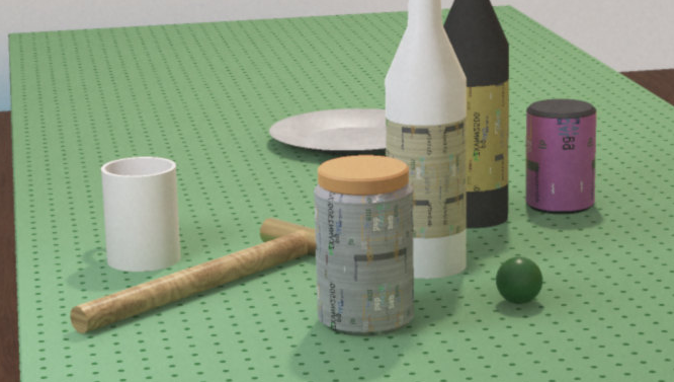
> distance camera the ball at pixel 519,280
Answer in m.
I'd estimate 1.58 meters.
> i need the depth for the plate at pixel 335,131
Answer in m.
2.21 meters from the camera.
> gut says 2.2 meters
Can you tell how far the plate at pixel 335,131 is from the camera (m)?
About 2.21 meters from the camera.
